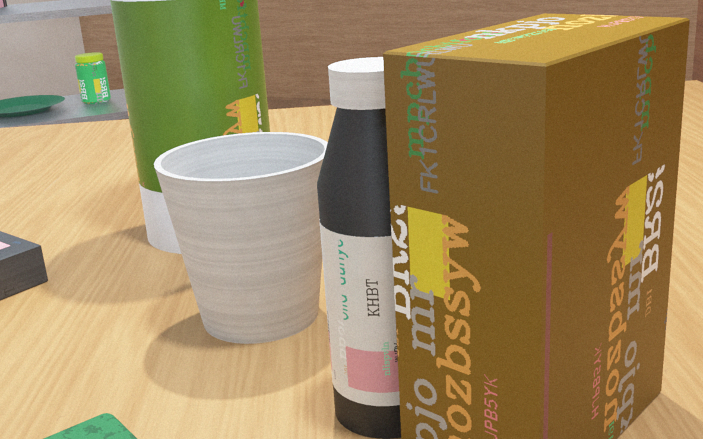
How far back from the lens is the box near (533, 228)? 9.4 inches
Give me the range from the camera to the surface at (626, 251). 11.2 inches
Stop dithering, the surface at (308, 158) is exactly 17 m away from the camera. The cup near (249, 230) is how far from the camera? 14.6 inches
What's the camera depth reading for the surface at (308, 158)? That 17 m doesn't fit this picture. I'd estimate 16.7 inches.
